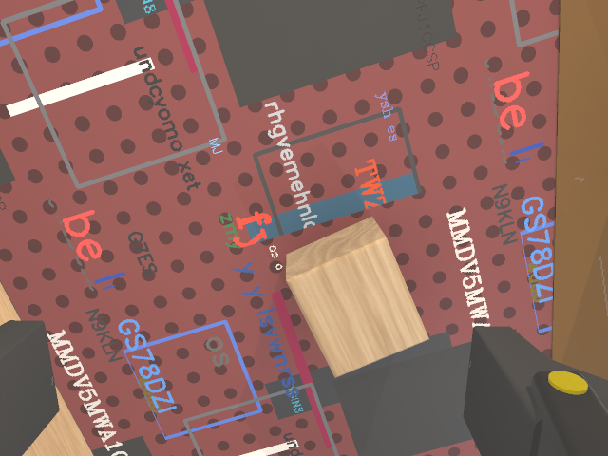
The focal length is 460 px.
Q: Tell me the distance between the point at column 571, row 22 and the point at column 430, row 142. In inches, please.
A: 2.6 inches
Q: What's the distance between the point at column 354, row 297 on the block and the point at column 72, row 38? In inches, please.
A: 5.5 inches
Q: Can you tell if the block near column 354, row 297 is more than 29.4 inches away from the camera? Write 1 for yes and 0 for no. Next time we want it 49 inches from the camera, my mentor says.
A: 0
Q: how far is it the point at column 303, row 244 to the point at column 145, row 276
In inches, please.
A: 2.7 inches
